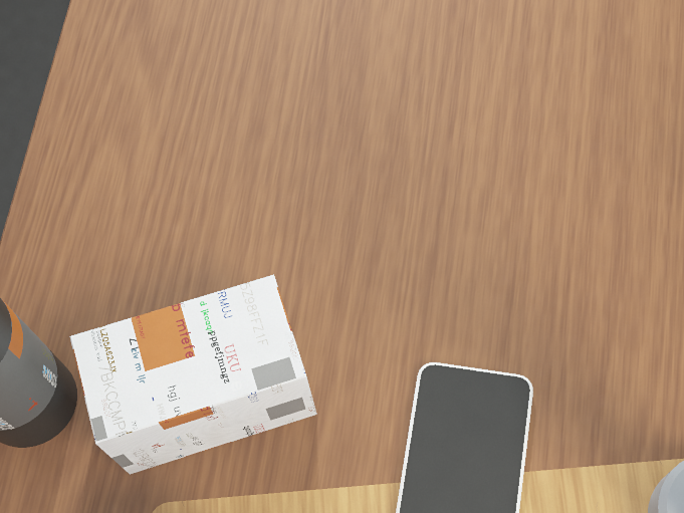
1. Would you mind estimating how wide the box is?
117 mm
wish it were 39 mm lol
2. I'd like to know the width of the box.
117 mm
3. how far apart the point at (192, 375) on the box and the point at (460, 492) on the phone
171 mm
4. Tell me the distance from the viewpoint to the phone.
612 mm
